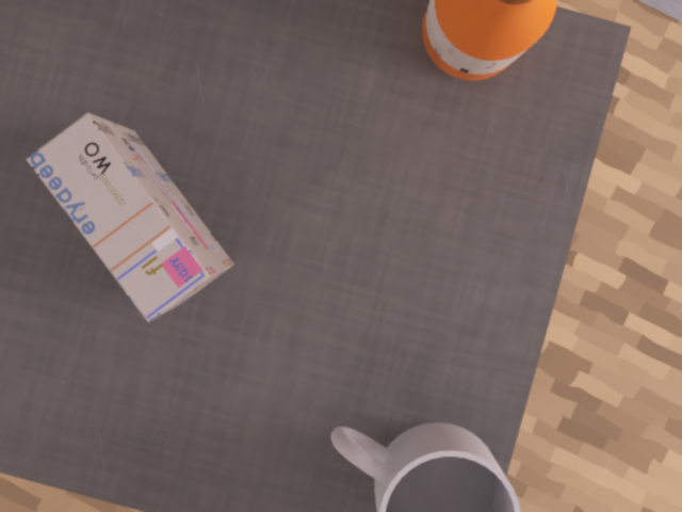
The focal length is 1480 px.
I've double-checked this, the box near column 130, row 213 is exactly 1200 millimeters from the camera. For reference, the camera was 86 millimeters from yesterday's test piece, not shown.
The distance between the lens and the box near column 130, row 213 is 1200 millimeters.
